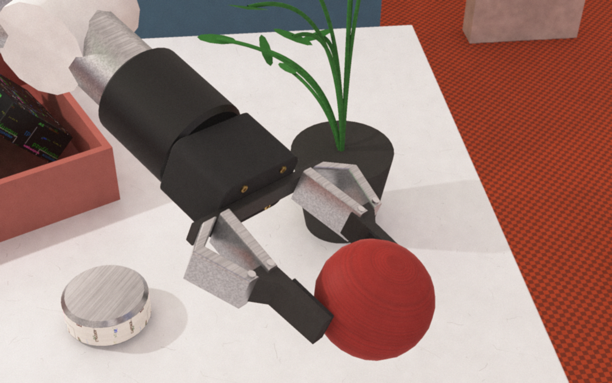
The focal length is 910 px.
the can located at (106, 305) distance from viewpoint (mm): 876
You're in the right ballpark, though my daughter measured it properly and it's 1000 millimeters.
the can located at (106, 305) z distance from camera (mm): 1000
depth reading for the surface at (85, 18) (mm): 650
